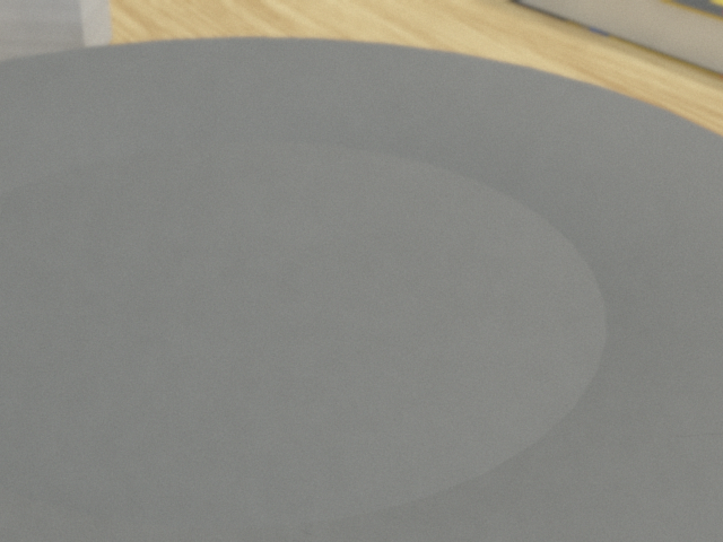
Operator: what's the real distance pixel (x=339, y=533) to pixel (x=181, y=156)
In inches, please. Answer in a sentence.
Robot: A string stretched from pixel (x=339, y=533) to pixel (x=181, y=156) would measure 5.7 inches.
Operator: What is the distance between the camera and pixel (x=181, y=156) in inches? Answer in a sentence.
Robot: The camera sees pixel (x=181, y=156) at a depth of 11.5 inches.
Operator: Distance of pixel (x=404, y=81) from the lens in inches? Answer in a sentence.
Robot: The camera is separated from pixel (x=404, y=81) by 12.6 inches.
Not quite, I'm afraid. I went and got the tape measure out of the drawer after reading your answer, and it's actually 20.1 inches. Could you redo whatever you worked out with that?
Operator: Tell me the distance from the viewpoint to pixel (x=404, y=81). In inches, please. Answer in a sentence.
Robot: The z-distance from the camera to pixel (x=404, y=81) is 20.1 inches.
